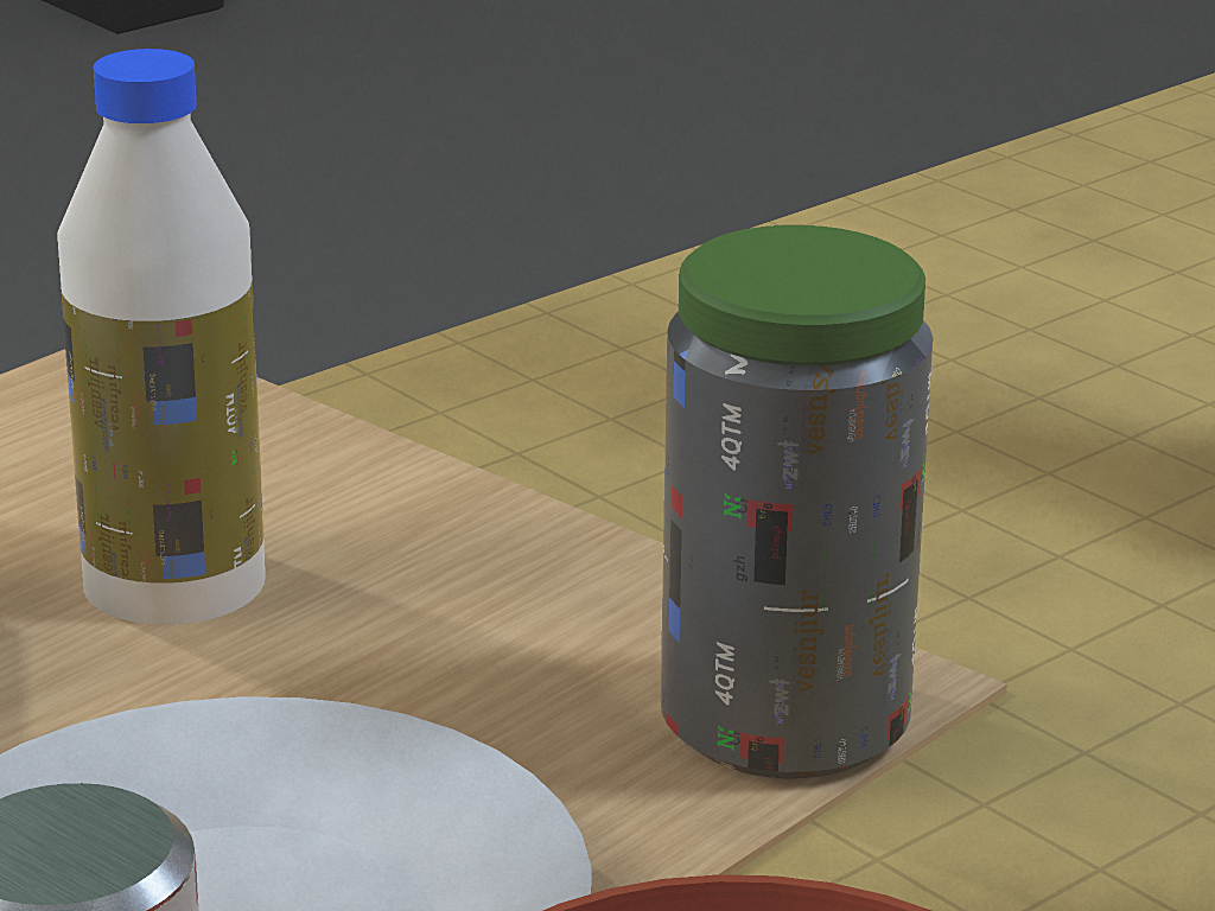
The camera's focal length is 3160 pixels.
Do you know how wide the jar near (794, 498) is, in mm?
73
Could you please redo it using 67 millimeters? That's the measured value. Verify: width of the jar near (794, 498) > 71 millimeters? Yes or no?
no
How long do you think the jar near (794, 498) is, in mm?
146
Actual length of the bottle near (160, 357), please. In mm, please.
166
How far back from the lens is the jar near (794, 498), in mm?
800
